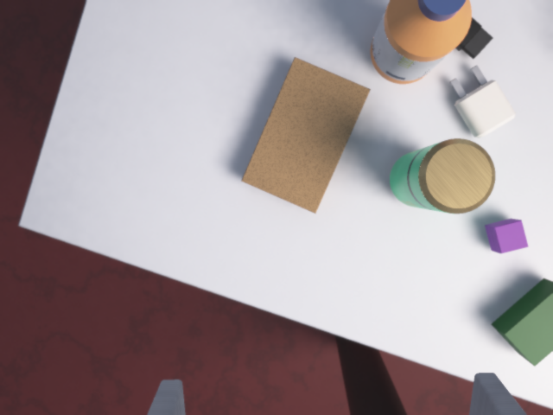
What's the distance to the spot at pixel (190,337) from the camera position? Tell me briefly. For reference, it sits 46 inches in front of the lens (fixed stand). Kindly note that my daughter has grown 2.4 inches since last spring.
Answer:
I'll go with the given 46 inches.
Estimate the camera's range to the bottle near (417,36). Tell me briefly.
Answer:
That's 12.6 inches.
